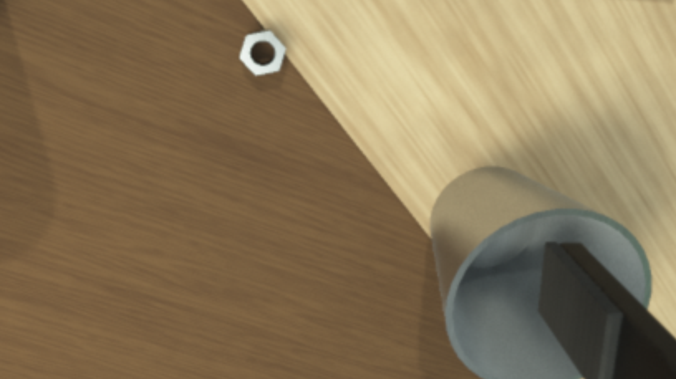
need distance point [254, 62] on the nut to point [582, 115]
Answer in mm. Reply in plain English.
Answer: Estimated: 175 millimetres.
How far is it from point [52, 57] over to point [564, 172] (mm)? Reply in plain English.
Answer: It's about 272 millimetres.
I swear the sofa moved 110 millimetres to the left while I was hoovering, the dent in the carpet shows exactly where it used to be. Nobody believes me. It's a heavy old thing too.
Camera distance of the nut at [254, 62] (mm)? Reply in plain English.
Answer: 285 millimetres or so.
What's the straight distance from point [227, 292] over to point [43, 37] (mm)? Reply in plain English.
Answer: I get 165 millimetres.
